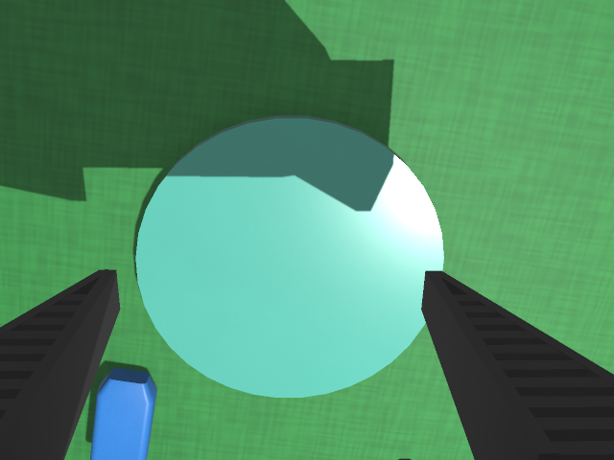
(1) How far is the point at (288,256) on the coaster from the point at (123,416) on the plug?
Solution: approximately 7.6 cm
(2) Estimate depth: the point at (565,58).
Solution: approximately 18.2 cm
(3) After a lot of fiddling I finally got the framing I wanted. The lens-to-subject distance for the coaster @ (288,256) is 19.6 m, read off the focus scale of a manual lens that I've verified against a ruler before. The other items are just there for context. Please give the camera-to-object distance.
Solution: Roughly 19.6 cm. The 19.6 m figure must have the wrong number or unit.
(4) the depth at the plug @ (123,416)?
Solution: approximately 20.8 cm
